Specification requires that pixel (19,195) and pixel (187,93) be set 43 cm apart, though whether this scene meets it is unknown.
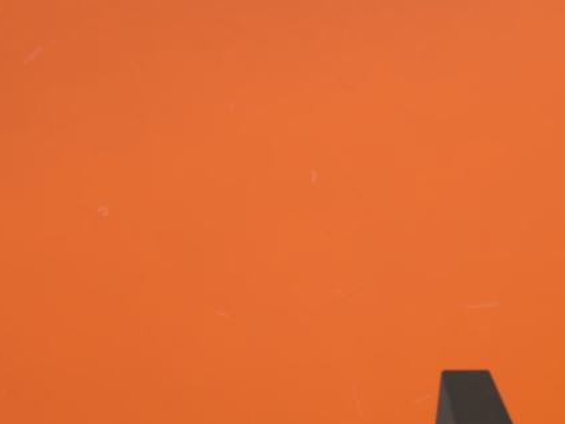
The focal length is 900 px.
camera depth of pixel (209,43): 34.2 cm
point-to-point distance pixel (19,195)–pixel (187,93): 10.6 cm
